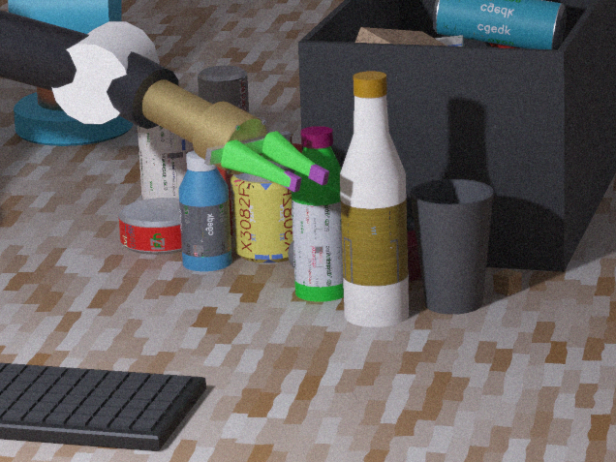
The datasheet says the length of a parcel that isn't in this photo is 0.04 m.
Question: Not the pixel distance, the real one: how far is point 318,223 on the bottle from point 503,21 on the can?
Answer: 0.39 m

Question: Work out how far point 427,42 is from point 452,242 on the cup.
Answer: 0.3 m

